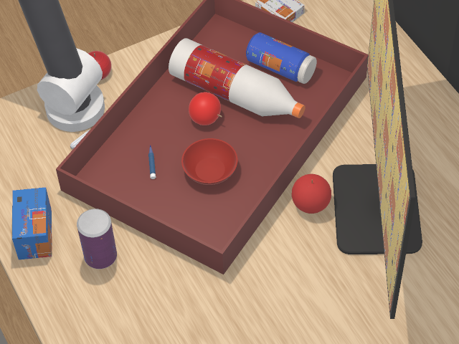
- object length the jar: 0.16 meters
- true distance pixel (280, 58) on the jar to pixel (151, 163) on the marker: 0.37 meters
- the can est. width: 0.06 meters
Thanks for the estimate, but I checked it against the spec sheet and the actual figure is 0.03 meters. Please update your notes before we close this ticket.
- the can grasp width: 0.03 meters
